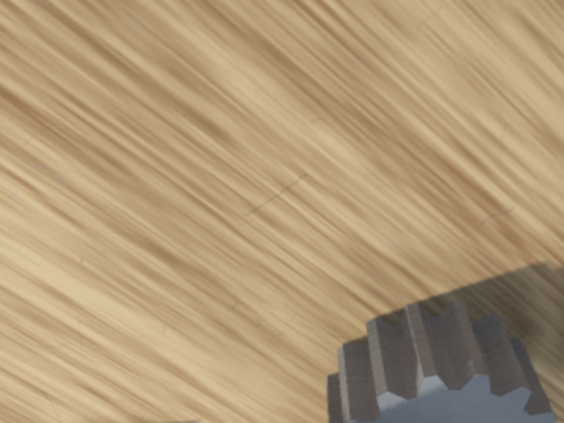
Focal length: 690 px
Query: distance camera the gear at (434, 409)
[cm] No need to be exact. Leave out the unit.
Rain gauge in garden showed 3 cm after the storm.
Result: 12
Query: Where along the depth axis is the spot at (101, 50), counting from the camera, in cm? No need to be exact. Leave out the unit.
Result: 11
